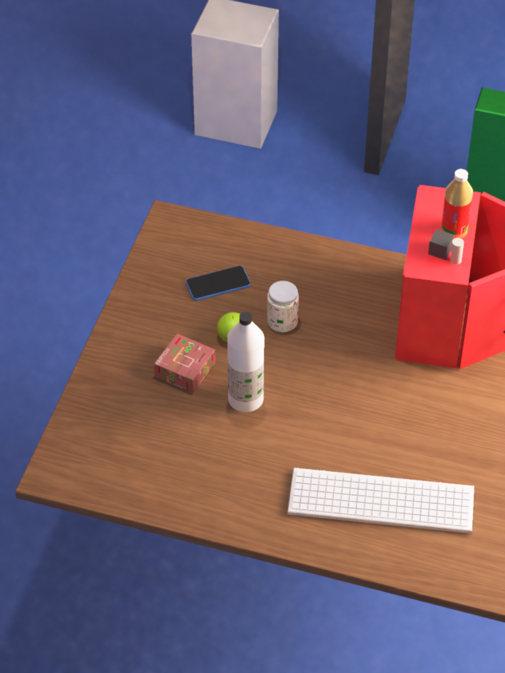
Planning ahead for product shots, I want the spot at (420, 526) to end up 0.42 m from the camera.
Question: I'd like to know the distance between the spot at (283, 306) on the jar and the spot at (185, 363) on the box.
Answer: 0.29 m

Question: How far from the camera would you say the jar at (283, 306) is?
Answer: 4.35 m

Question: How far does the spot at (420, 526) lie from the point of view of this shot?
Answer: 4.02 m

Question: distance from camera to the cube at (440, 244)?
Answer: 4.13 m

